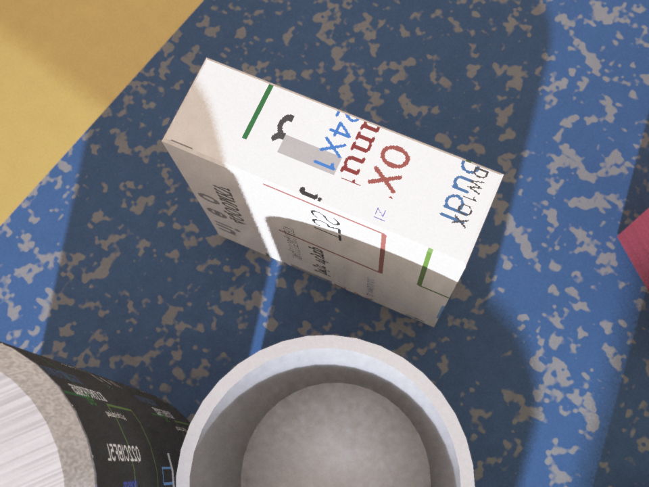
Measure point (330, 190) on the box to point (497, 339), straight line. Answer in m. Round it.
approx. 0.1m
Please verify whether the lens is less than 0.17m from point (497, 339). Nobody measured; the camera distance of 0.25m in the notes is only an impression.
no
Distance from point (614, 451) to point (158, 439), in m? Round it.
approx. 0.14m
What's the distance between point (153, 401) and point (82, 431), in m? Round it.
approx. 0.09m
